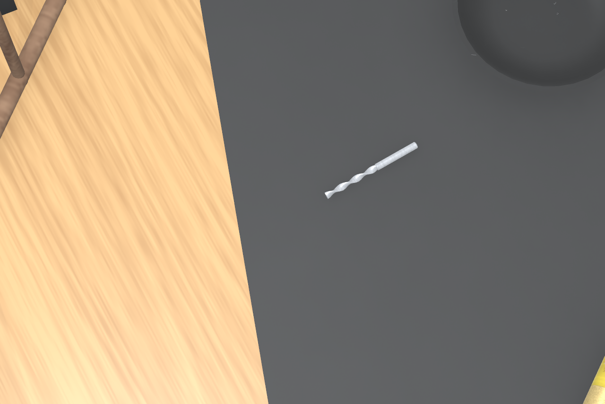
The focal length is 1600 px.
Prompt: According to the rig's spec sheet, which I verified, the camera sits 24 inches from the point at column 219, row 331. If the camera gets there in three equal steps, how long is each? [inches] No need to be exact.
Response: 8 inches

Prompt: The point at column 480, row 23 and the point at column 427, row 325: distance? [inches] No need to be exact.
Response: 5 inches

